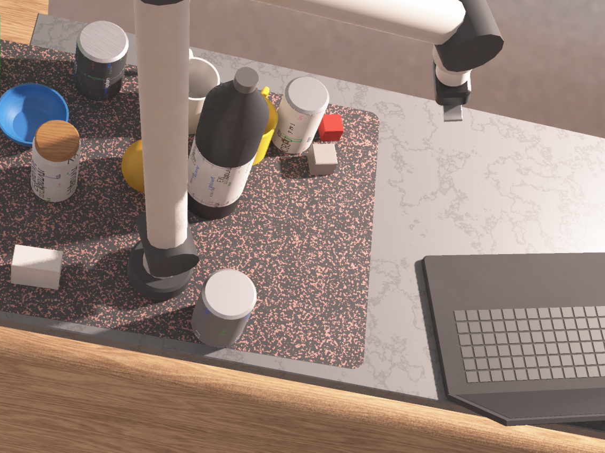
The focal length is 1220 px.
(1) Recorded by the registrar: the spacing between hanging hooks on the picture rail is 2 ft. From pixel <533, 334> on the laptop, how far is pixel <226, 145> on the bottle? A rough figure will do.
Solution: 2 ft
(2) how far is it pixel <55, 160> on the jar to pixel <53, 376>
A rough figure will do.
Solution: 3 ft
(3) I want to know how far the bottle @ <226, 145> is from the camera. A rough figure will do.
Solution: 5 ft
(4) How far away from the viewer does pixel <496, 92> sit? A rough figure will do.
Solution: 7 ft
